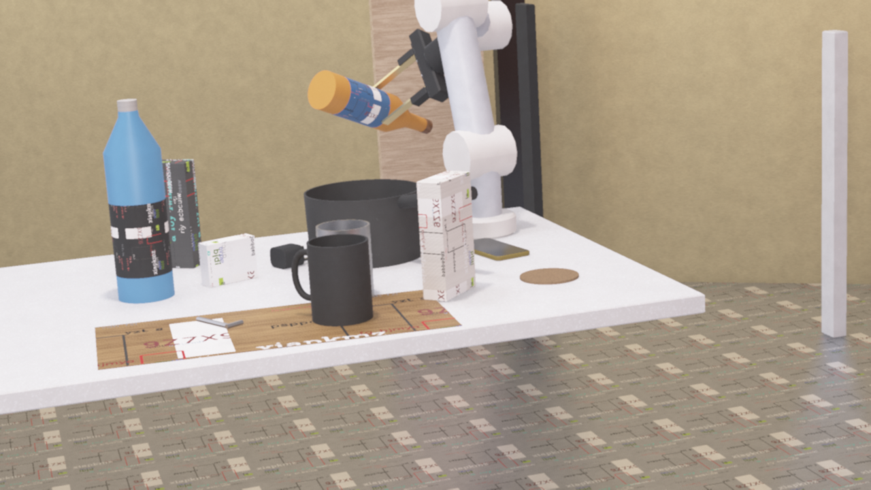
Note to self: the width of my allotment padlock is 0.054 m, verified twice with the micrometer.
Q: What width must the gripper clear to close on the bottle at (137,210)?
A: 0.09 m
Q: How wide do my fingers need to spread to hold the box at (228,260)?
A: 0.09 m
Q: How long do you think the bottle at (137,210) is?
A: 0.31 m
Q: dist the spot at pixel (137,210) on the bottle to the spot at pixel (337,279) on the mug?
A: 0.38 m
